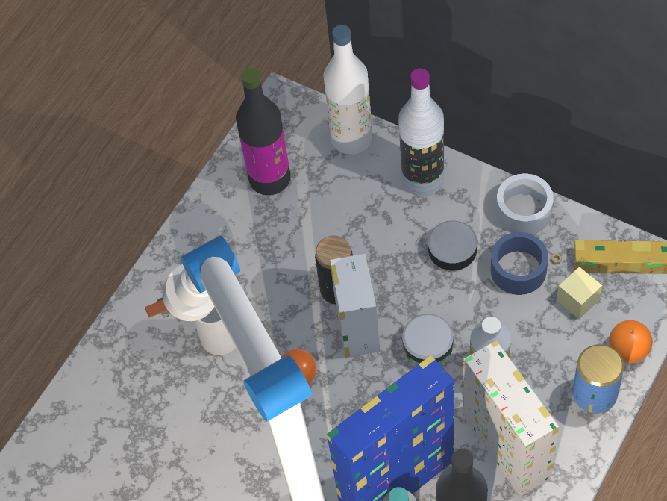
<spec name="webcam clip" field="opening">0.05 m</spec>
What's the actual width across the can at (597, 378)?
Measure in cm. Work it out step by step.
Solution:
Depth ≈ 234.6 cm
Endpoints: (575, 374), (620, 383)
Size in pixels = √((620 − 575)² + (383 − 374)²) = 46 px
Focal length ≈ 1490 px
Real size = depth × size in pixels ÷ focal length = 234.6 × 46 ÷ 1490 = 7.2 cm
